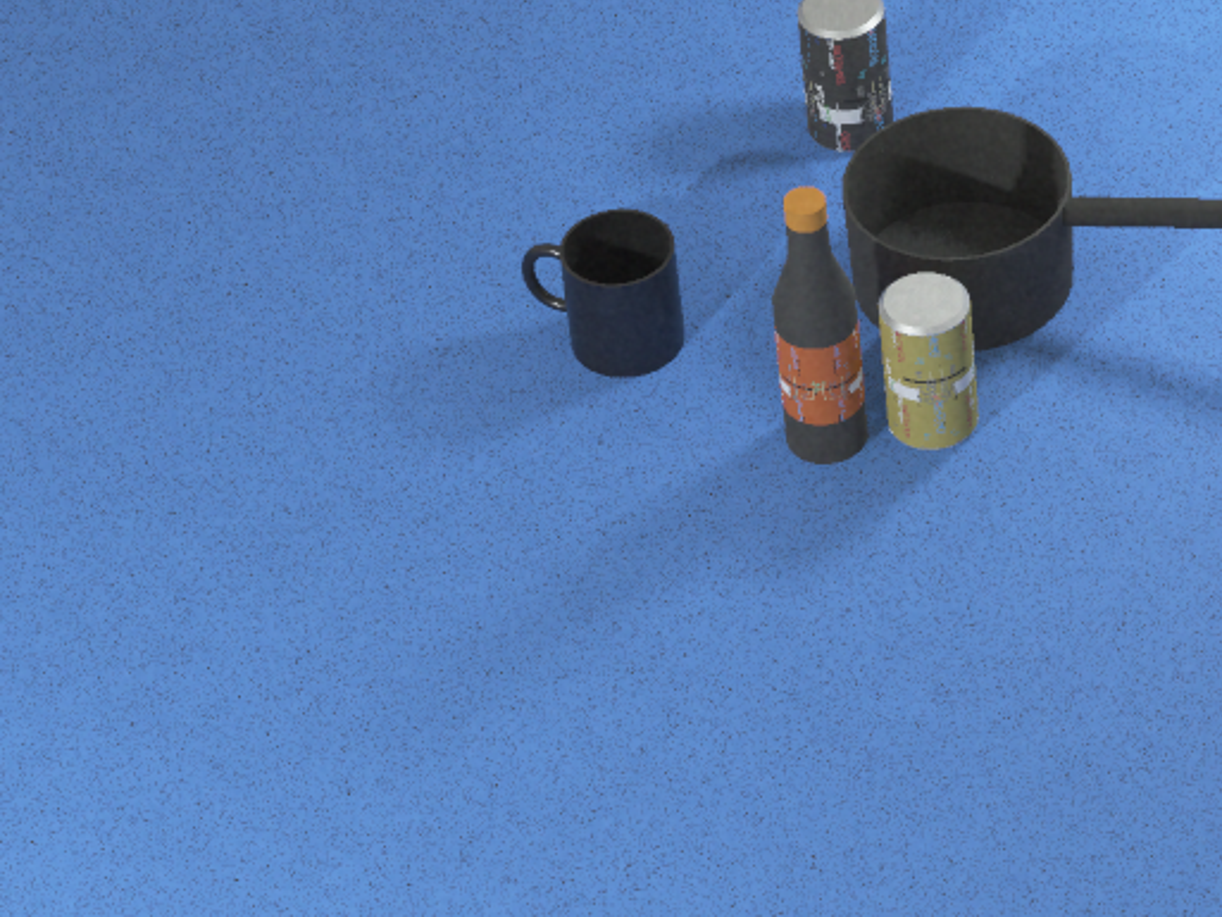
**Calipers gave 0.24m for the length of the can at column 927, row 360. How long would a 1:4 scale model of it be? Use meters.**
0.06m

